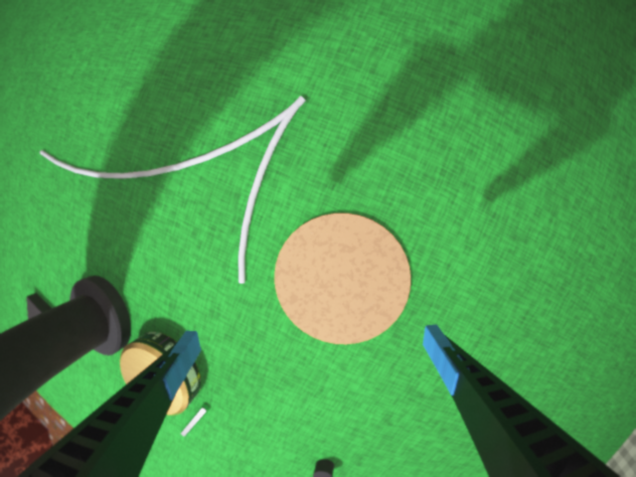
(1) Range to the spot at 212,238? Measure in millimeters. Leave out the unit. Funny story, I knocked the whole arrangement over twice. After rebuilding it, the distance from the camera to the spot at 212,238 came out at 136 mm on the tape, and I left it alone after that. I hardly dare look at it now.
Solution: 136
